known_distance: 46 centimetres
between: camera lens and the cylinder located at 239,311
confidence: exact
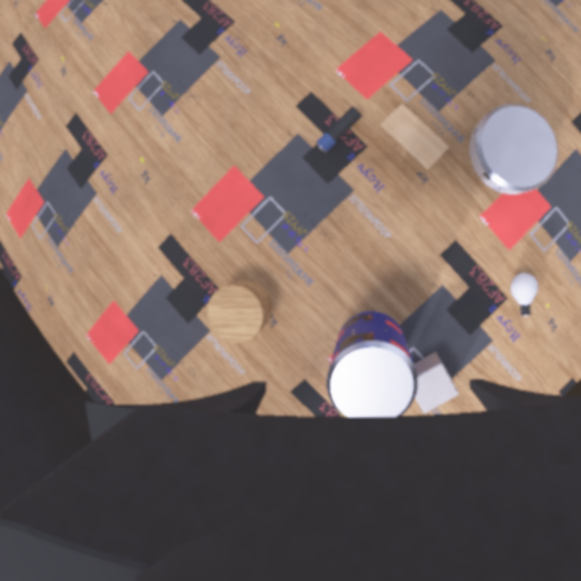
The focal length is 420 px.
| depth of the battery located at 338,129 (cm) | 44 |
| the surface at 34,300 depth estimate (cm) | 57 |
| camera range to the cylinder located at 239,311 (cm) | 46 |
